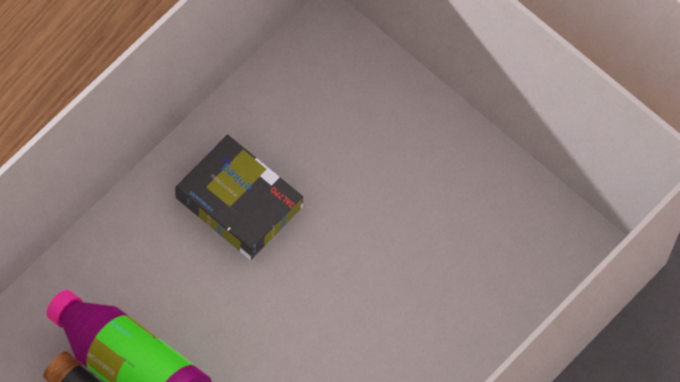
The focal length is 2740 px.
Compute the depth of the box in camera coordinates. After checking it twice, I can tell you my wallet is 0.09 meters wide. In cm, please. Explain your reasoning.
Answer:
Actual size ≈ 9.2 cm
Edge pixels: (199, 163), (279, 230)
Apparent size = √((279 - 199)² + (230 - 163)²) = 104 px
Distance from the camera = focal length · actual size / apparent size = 2740 · 9.2 / 104 = 242.4 cm
